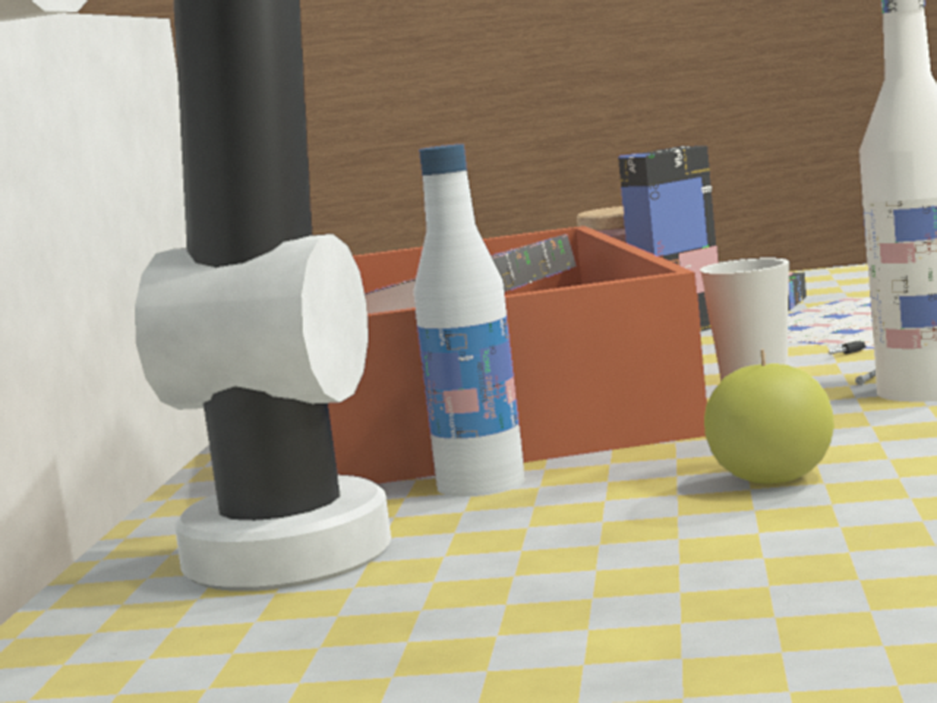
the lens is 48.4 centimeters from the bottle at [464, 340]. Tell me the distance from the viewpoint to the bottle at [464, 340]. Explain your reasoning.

Distance from the camera ~ 48.4 cm, as given
No estimate is needed, so the answer is 48.4 cm.
